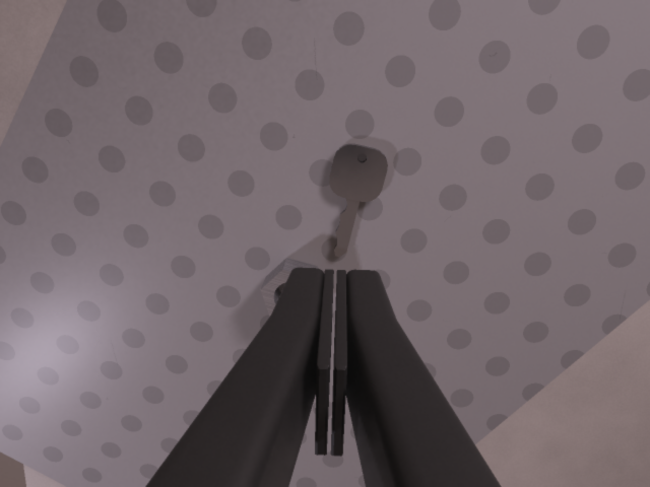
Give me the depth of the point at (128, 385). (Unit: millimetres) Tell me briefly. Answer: I'd say 251 mm.
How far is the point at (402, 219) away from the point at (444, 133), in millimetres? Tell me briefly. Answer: I get 41 mm.
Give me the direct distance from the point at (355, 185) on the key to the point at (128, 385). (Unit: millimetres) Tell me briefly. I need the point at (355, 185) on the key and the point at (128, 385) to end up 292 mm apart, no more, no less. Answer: Looks like 166 mm.
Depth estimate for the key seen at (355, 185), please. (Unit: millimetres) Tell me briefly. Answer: Somewhere near 199 mm.
